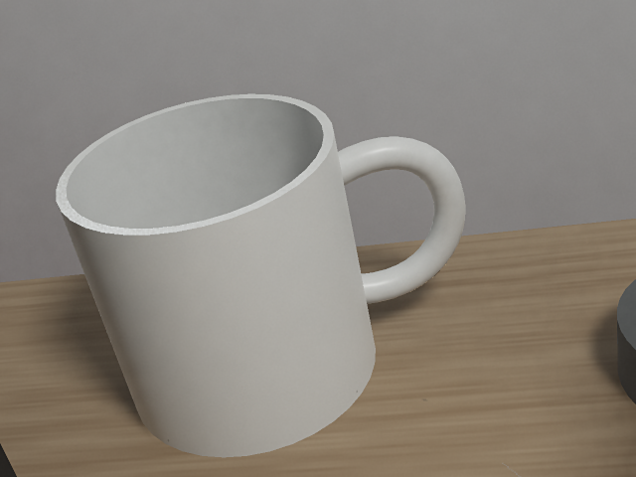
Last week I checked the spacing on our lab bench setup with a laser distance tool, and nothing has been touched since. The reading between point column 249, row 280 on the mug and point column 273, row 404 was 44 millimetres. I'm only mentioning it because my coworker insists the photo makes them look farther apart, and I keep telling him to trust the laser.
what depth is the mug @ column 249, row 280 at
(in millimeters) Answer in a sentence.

It's 249 mm away.

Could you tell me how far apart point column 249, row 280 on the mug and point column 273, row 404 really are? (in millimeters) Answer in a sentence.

It comes to 44 mm.

